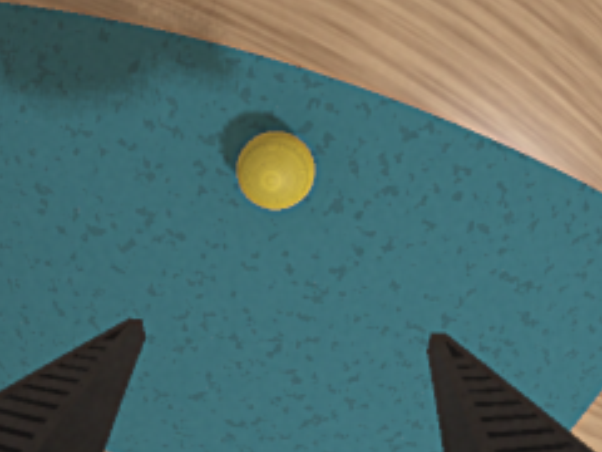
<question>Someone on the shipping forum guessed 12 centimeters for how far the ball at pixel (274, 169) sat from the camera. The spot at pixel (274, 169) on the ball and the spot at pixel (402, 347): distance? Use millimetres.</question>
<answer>roughly 168 mm</answer>
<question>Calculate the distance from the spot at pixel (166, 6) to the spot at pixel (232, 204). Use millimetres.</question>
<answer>roughly 128 mm</answer>
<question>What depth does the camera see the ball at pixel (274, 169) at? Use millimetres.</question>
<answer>roughly 226 mm</answer>
